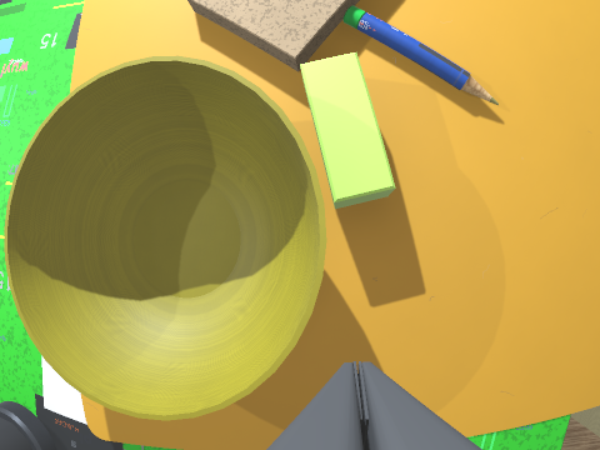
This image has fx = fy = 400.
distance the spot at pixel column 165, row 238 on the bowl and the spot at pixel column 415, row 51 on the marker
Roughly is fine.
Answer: 21cm
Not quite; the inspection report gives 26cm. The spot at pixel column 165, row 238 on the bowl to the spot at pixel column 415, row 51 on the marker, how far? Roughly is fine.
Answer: 26cm
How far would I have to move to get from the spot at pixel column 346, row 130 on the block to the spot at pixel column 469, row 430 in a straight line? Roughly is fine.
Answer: 27cm
